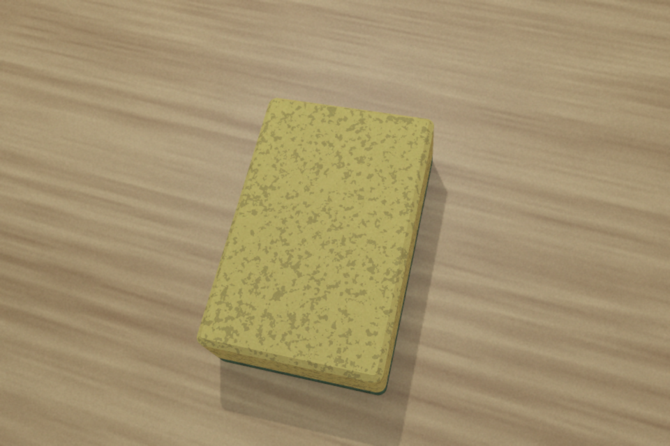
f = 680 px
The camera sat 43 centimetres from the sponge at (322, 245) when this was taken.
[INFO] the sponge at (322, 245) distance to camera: 43 centimetres
